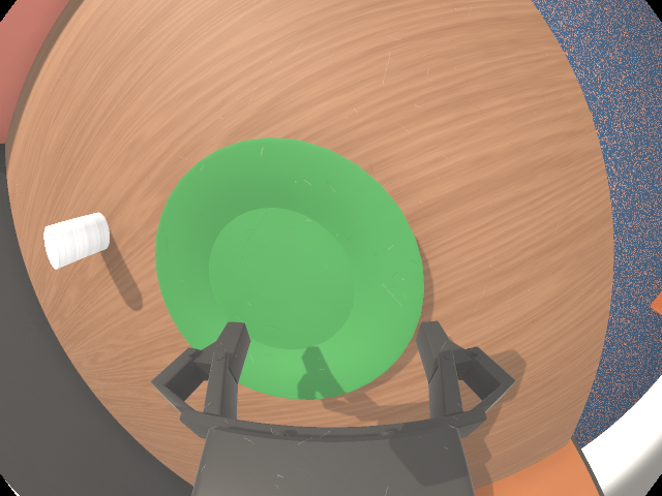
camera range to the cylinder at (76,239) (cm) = 13.4
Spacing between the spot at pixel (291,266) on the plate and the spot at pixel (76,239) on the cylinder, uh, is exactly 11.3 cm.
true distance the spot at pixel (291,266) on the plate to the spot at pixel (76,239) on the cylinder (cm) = 11.3
